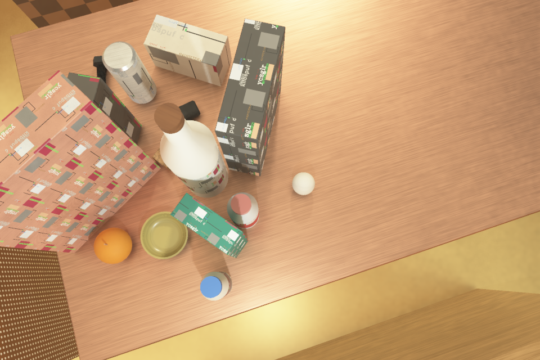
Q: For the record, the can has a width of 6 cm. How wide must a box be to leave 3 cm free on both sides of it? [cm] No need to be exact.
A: 12 cm
